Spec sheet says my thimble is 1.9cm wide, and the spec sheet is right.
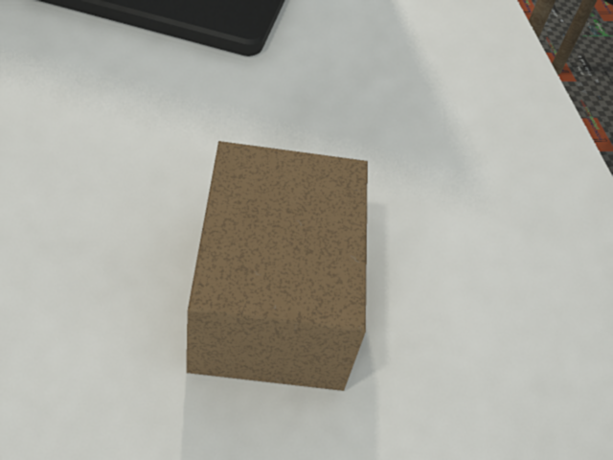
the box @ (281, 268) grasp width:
6.4cm
